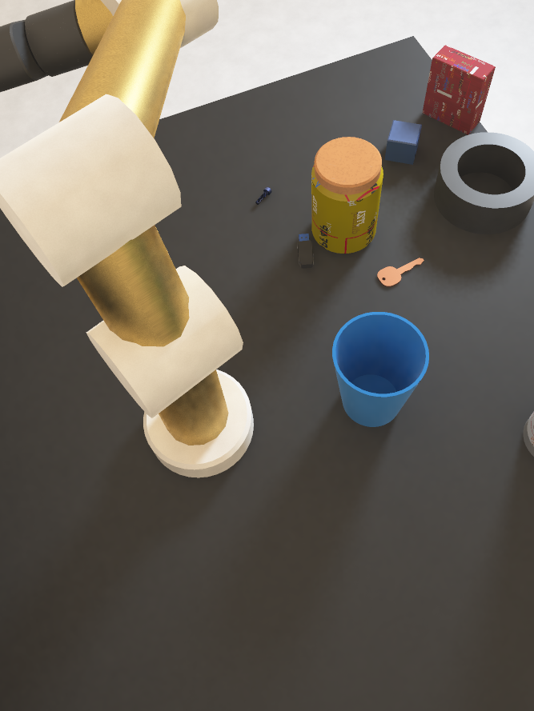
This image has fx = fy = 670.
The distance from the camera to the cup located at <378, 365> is 70 cm.
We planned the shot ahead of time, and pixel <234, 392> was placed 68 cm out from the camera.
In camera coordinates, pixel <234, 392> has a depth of 68 cm.
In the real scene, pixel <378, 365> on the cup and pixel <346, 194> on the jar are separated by 18 cm, point to point.
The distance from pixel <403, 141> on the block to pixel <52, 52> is 41 cm.
